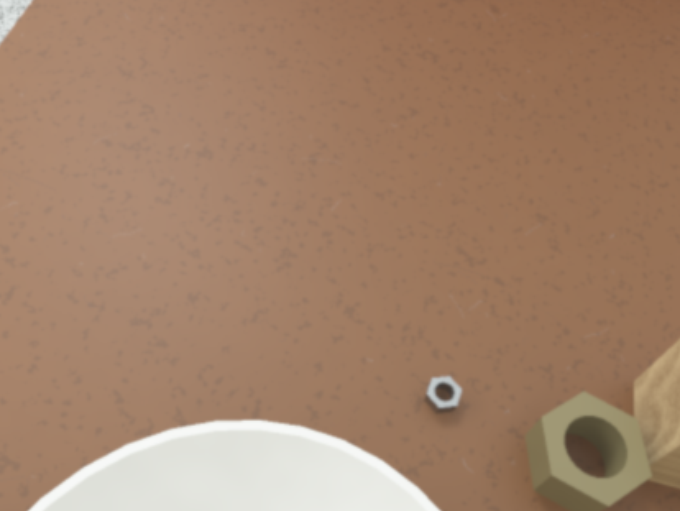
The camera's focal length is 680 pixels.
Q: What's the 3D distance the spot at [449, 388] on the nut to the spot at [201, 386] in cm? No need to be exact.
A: 10 cm
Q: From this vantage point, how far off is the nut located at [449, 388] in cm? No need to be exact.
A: 28 cm
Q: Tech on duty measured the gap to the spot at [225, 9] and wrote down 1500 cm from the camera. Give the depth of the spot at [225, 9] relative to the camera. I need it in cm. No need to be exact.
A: About 41 cm, going by the photo. Is 1500 cm a typo?
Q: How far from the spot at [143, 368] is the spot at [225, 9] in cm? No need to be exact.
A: 23 cm
